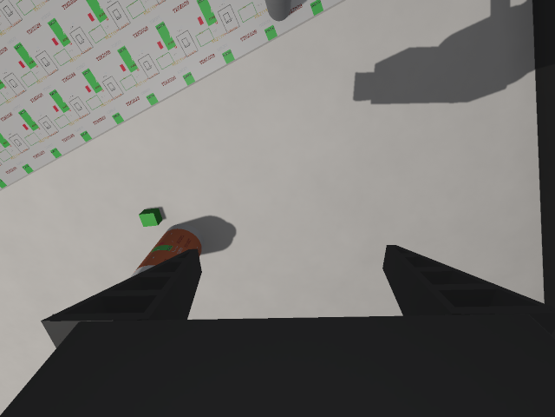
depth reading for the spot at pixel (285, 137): 34.7 centimetres.
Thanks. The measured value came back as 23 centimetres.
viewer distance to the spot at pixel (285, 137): 23 centimetres.
